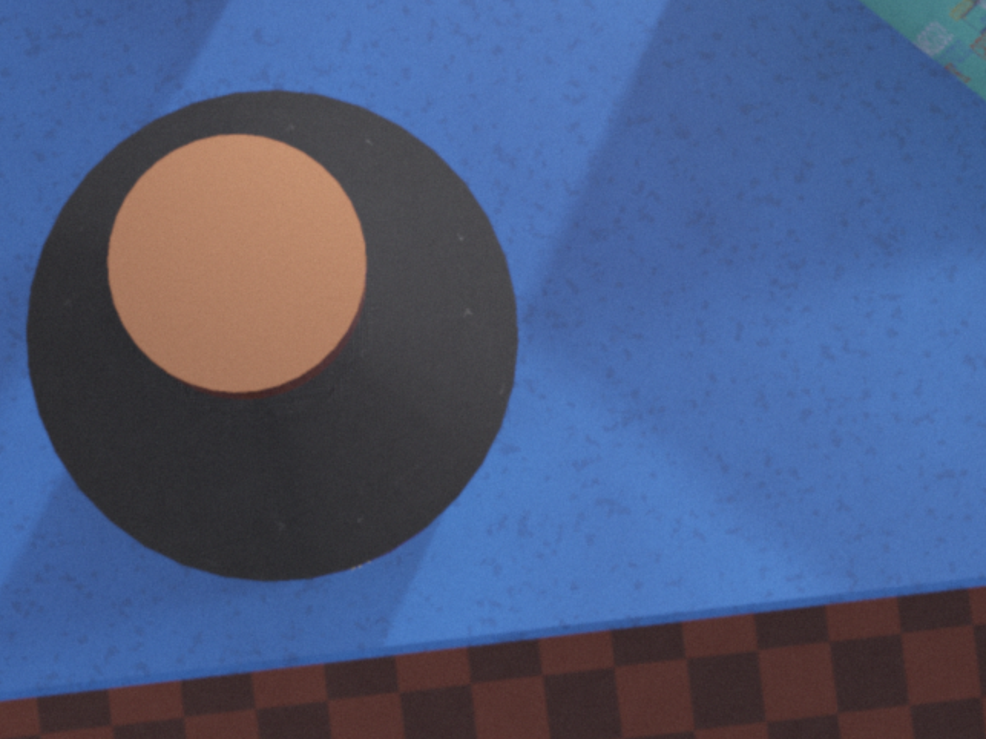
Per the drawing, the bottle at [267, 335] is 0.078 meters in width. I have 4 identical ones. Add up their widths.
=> 0.312 meters.
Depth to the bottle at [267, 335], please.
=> Approximately 0.369 meters.
